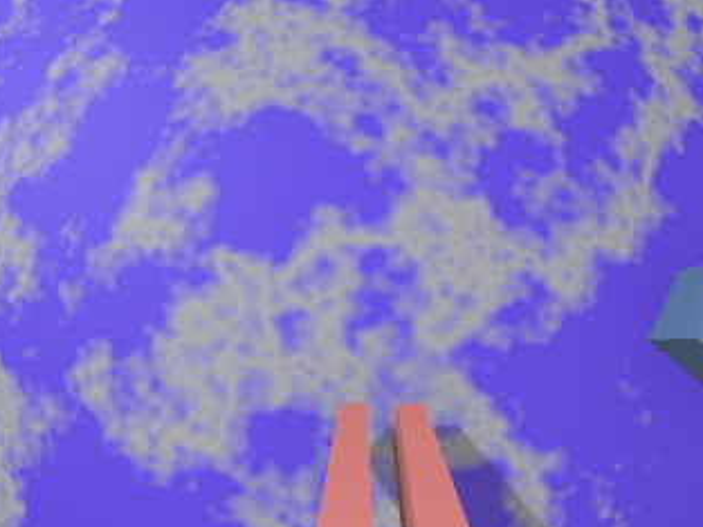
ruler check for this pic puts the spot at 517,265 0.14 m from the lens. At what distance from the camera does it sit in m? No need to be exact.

0.14 m

